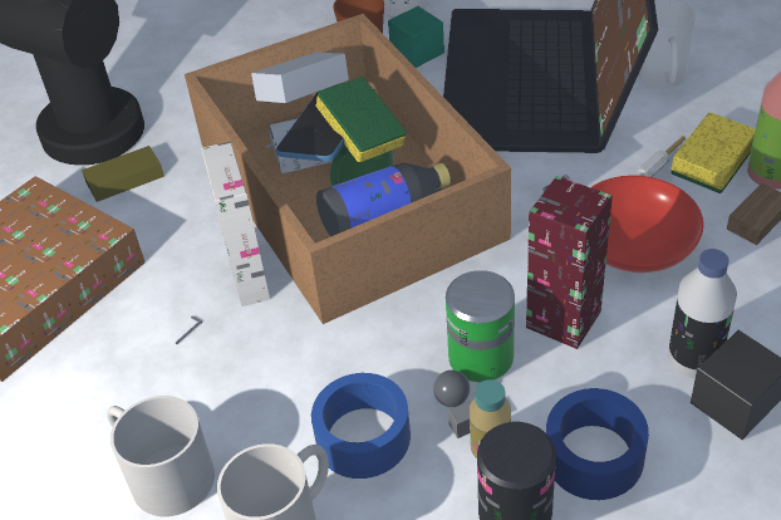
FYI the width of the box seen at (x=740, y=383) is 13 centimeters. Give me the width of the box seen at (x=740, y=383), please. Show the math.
True size = 13.0 cm (as stated)
So the width is 13.0 cm.
